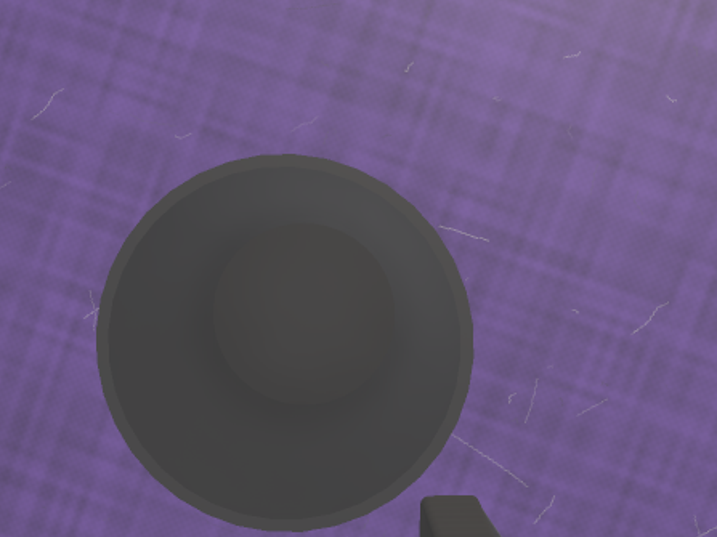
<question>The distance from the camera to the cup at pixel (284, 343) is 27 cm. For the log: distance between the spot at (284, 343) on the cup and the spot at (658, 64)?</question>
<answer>12 cm</answer>
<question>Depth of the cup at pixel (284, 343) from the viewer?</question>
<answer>27 cm</answer>
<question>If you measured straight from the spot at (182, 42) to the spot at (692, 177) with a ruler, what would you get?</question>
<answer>14 cm</answer>
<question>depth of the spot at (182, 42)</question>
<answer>27 cm</answer>
